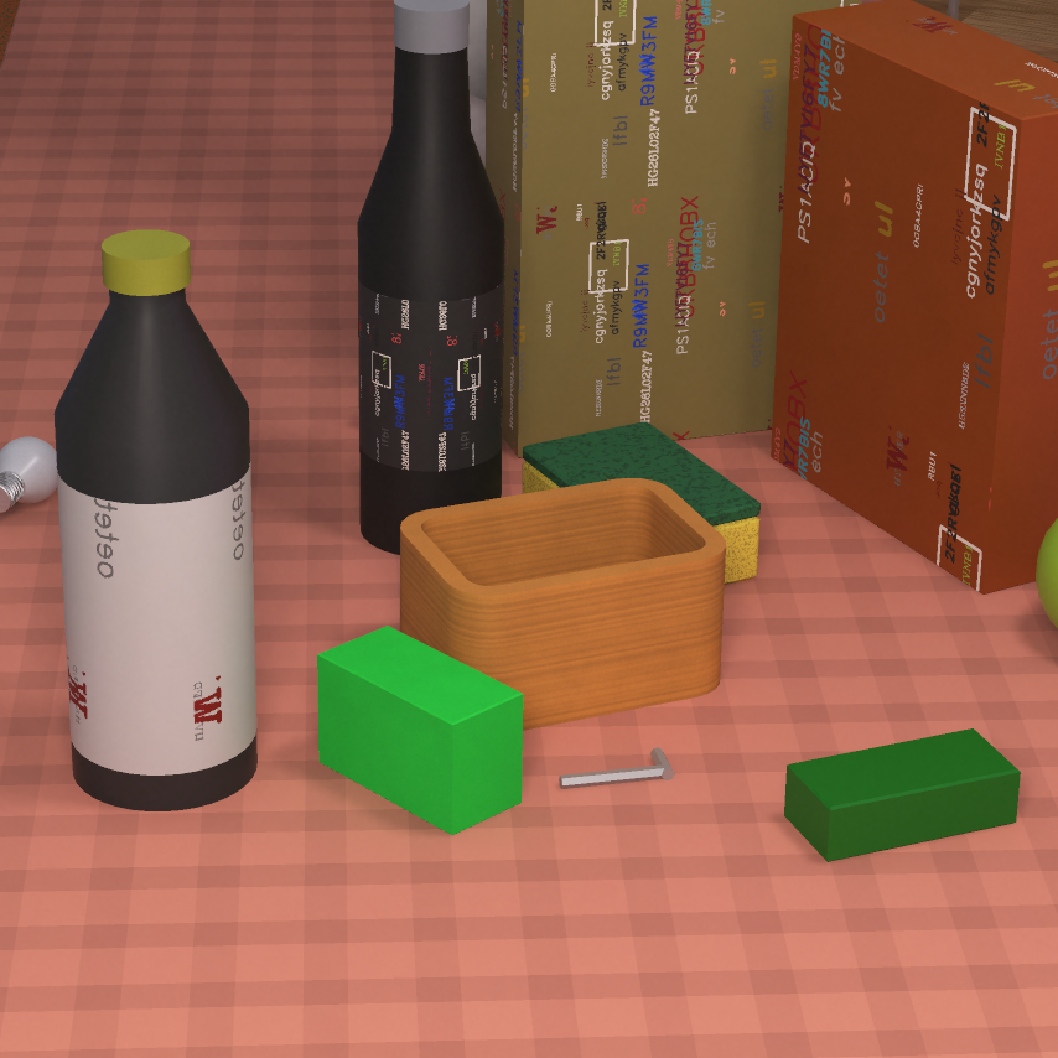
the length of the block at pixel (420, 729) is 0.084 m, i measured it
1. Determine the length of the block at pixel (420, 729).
0.084 m
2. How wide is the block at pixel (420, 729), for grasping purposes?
0.056 m
